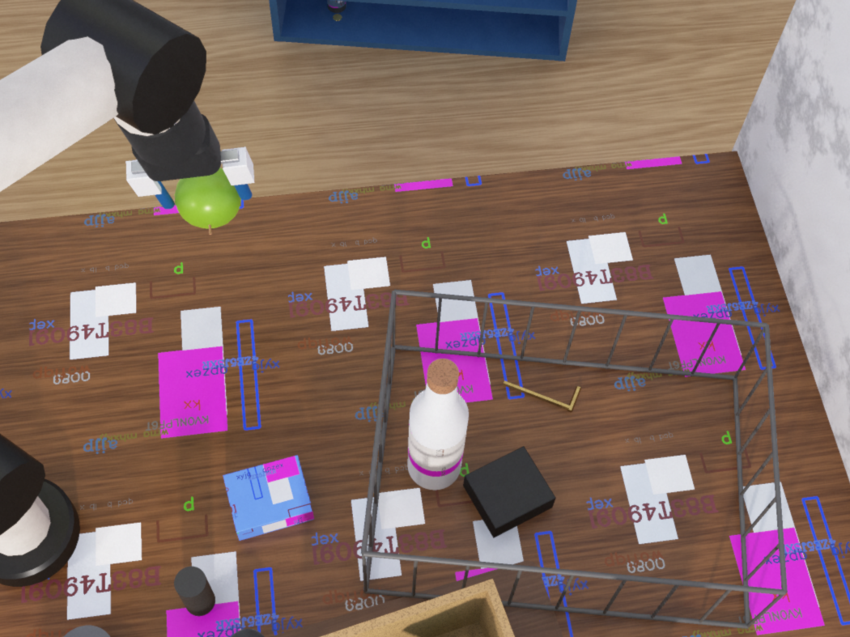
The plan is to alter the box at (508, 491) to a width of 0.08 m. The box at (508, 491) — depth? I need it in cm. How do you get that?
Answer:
Real span ≈ 8.1 cm
Endpoints: (476, 508), (541, 474)
Span in the image = √((541 − 476)² + (508 − 474)²) = 73 px
Focal length ≈ 1140 px
Distance = focal length × real span ÷ span in the image = 1140 × 8.1 ÷ 73 = 126.5 cm
